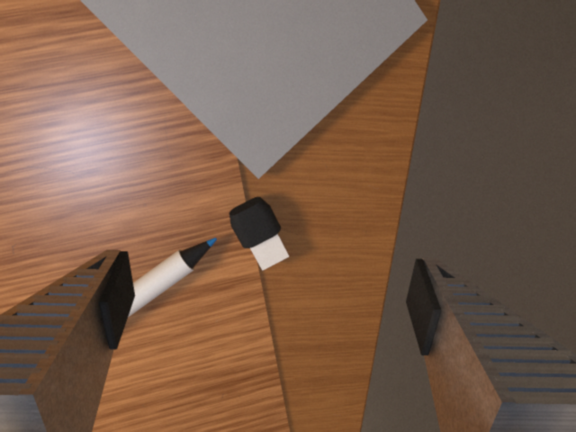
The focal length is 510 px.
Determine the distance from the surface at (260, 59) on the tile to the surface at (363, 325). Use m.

0.163 m

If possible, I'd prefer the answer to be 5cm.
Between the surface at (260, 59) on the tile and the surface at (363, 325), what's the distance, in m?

0.163 m

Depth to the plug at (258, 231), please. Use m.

0.25 m

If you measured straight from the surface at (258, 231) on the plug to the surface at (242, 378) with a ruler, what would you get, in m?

0.097 m

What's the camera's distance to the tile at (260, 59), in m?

0.226 m

